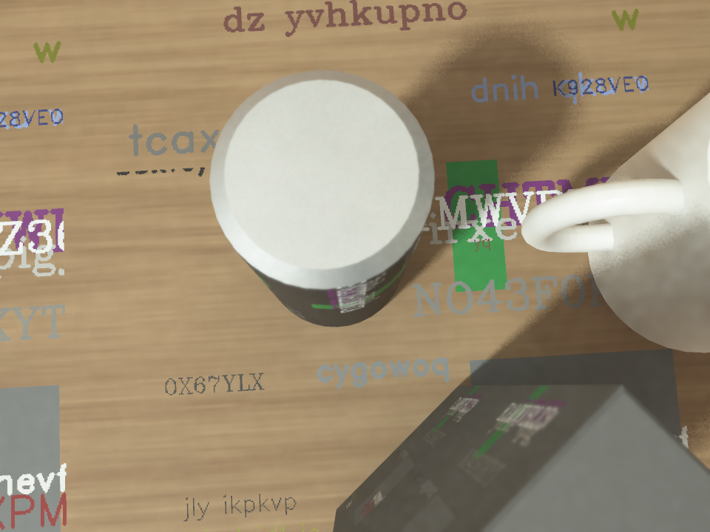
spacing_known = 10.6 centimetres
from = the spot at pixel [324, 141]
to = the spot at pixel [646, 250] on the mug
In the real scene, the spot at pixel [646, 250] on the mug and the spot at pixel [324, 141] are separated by 10.6 centimetres, point to point.
